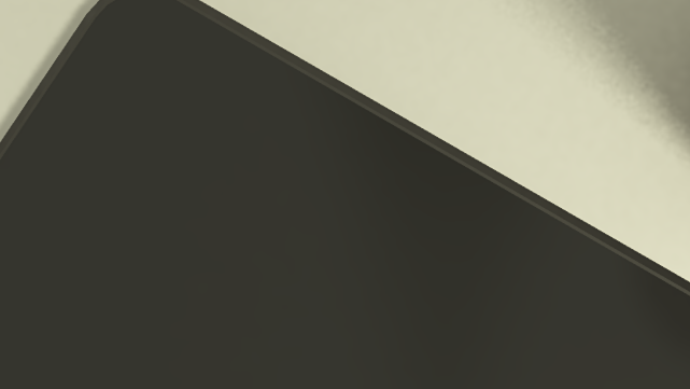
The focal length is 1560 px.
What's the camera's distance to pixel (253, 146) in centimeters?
21 cm

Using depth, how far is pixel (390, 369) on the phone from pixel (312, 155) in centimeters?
3 cm

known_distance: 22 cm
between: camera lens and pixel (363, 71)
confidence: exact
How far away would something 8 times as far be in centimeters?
176 cm

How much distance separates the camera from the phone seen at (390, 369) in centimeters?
20.3 cm

